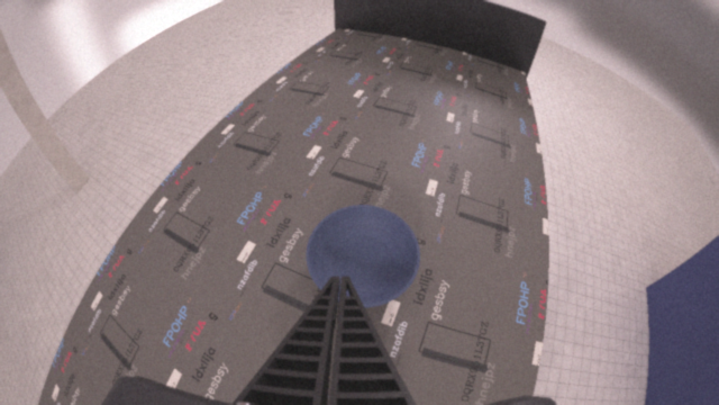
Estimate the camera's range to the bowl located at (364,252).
Around 293 mm
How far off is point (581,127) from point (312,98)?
Around 2021 mm
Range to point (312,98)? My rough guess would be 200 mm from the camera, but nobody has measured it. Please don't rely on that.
Around 475 mm
